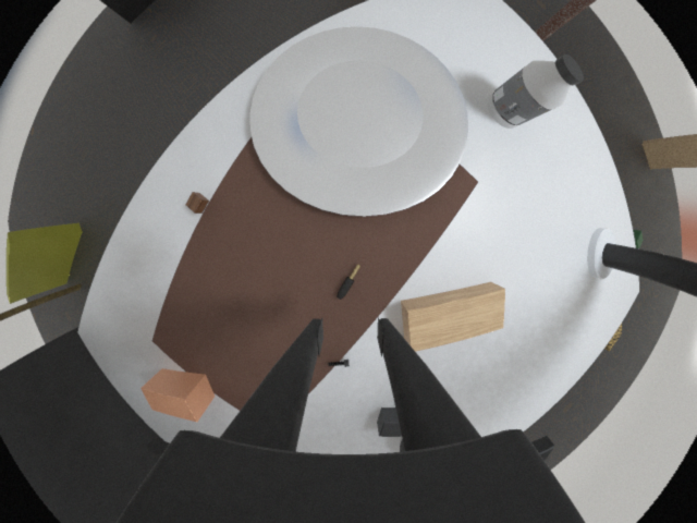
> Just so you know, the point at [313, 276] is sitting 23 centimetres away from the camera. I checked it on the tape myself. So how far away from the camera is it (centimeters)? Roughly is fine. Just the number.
23
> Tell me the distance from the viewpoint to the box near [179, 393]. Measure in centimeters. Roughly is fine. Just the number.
21
